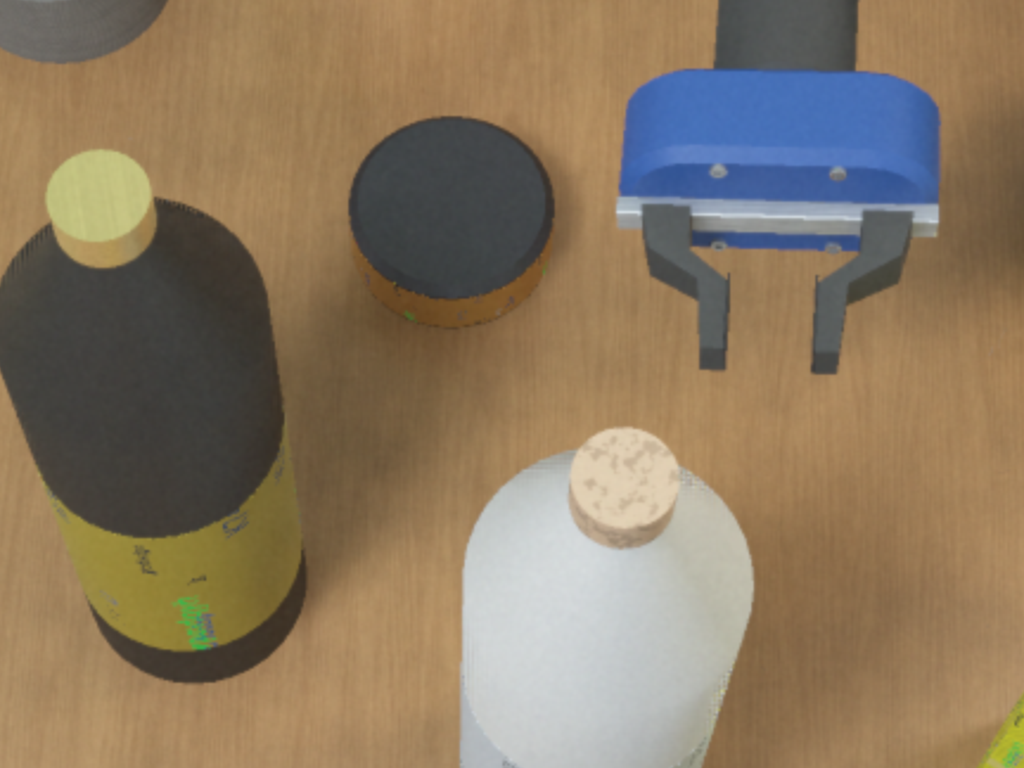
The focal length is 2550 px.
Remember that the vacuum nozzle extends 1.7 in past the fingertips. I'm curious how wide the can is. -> 3.3 in.
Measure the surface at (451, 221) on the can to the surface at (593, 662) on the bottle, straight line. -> 13.5 in.
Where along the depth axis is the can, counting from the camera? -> 41 in.
